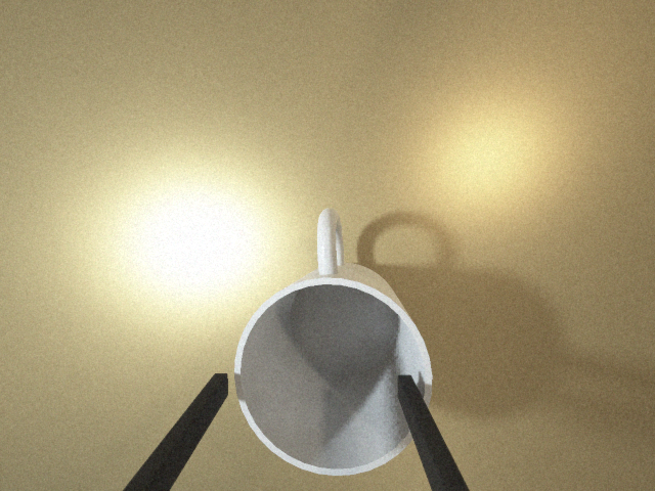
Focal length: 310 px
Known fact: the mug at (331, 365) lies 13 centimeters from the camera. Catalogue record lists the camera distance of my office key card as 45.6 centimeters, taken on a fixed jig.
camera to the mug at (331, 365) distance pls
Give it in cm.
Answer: 13
